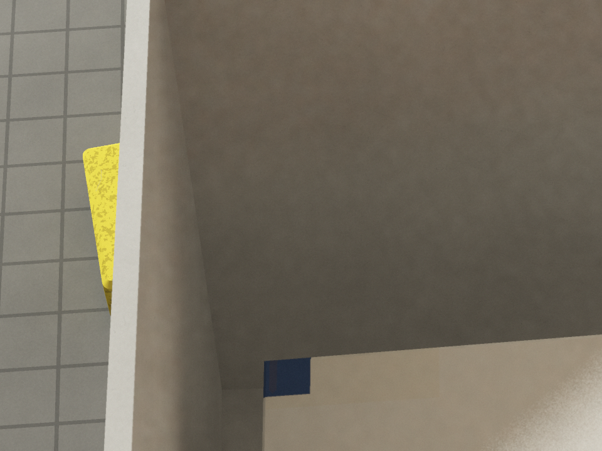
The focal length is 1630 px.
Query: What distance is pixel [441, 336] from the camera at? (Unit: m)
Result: 0.513 metres
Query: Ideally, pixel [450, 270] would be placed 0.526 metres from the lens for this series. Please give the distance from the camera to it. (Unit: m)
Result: 0.481 metres
